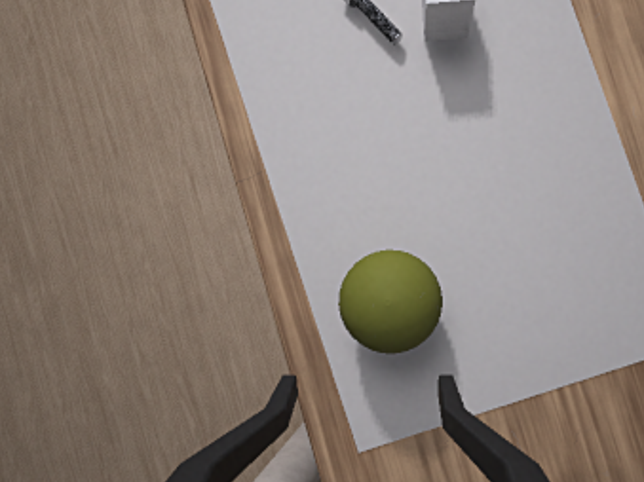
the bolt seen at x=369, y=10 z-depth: 0.353 metres
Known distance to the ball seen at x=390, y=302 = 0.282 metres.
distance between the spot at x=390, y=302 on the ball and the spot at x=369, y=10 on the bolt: 0.219 metres
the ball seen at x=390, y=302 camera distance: 0.282 metres
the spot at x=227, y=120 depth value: 0.39 metres
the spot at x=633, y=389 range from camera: 0.31 metres
